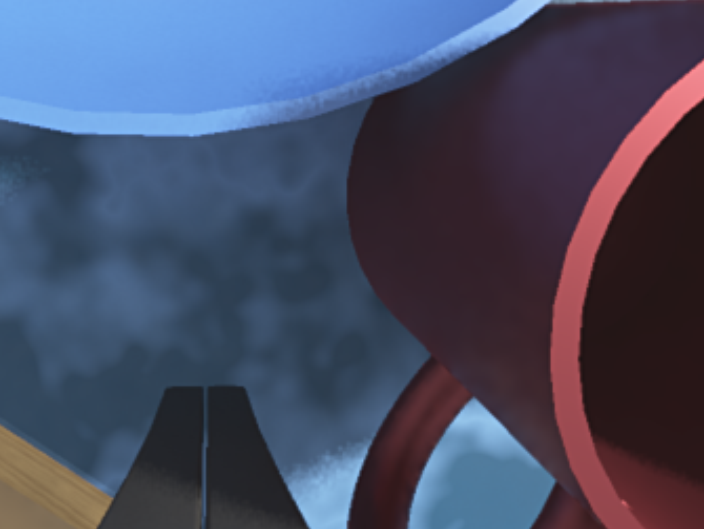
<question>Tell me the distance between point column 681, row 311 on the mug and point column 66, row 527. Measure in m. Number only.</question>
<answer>0.926</answer>
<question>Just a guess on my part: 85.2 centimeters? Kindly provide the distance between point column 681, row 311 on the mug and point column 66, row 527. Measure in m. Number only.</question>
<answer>0.926</answer>
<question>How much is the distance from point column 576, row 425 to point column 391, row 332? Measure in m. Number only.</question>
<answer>0.09</answer>
